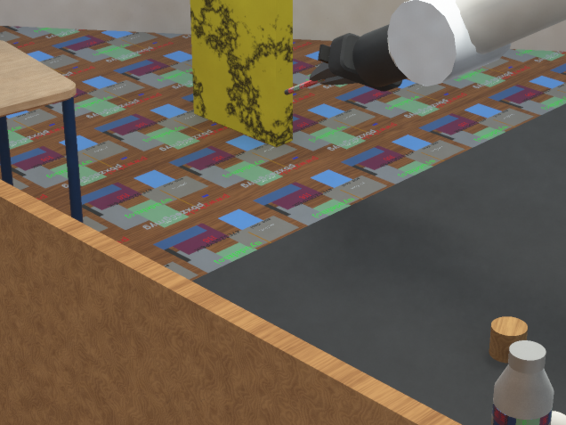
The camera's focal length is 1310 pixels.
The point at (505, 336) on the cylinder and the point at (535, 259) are 22.1 cm apart.
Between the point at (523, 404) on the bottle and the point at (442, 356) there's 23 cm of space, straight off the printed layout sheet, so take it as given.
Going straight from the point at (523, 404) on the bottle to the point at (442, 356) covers 23 cm.
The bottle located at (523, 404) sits 107.2 cm from the camera.
